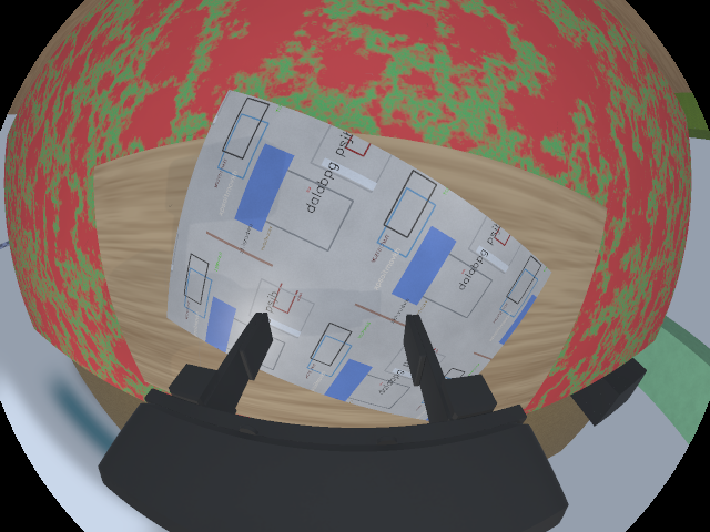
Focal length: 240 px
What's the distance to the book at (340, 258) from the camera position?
around 12.4 centimeters

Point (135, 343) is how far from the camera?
around 17.5 centimeters

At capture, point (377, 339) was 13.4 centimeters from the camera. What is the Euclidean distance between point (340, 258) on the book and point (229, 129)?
around 9 centimeters

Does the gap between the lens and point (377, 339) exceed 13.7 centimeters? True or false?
false

